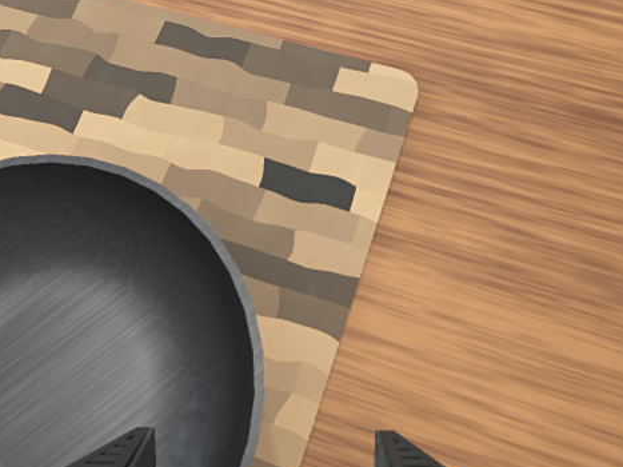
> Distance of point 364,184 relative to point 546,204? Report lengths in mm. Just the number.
68
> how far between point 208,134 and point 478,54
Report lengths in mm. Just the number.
113
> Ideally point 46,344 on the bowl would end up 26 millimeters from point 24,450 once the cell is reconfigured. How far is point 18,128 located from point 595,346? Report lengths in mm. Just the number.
237
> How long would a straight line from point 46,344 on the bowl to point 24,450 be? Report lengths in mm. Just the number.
36
